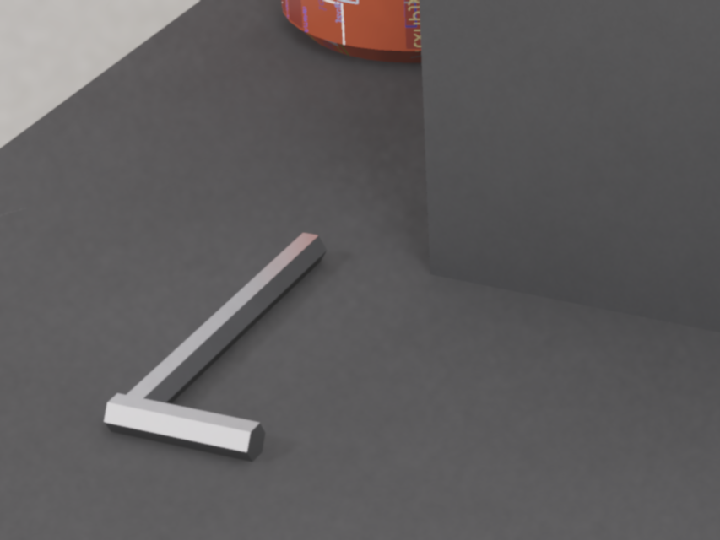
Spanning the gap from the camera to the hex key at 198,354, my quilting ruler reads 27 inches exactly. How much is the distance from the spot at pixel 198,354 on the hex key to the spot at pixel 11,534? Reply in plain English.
I get 4 inches.
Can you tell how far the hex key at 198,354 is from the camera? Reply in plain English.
Using the given value, 27 inches.
